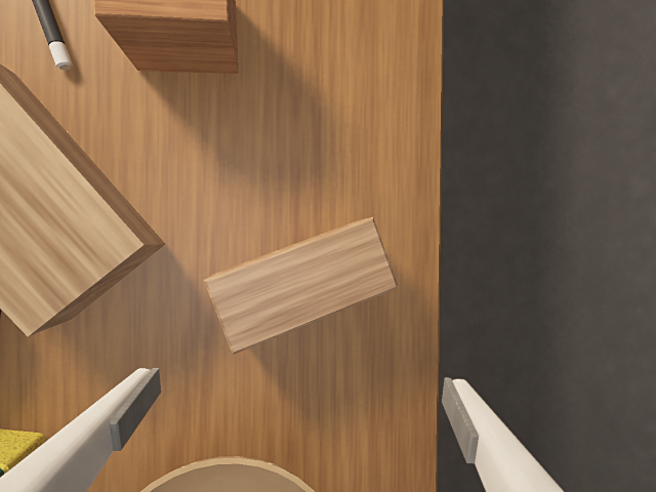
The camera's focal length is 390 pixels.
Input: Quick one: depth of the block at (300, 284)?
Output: 191 millimeters
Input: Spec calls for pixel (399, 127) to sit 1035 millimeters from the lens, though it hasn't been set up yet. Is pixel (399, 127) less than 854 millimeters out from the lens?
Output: yes
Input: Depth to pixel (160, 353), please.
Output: 219 millimeters
